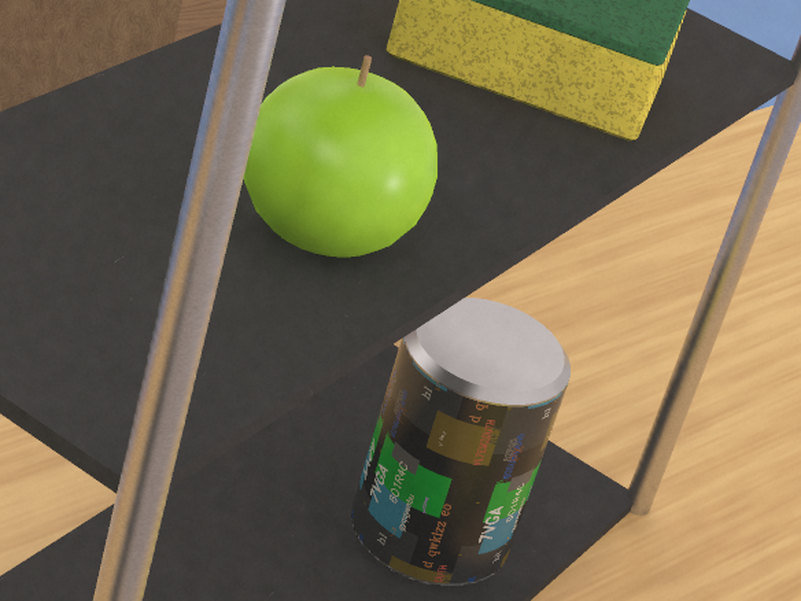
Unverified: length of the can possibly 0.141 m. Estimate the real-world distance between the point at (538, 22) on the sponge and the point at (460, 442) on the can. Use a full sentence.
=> The segment joining the point at (538, 22) on the sponge and the point at (460, 442) on the can has a length of 0.196 m.
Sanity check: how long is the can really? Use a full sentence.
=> The span of the can along its longest direction is 0.126 m.
